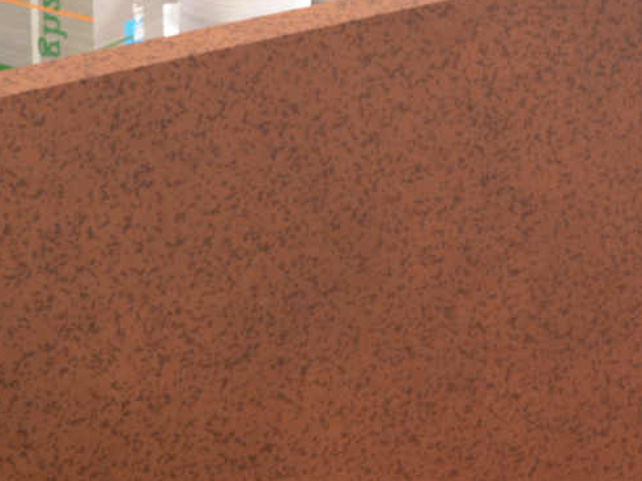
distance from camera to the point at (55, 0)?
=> ~1.427 m.
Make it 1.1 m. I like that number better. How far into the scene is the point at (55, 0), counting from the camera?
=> ~1.427 m.
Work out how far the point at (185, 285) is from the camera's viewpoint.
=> ~0.876 m.
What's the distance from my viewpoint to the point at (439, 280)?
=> ~0.939 m.
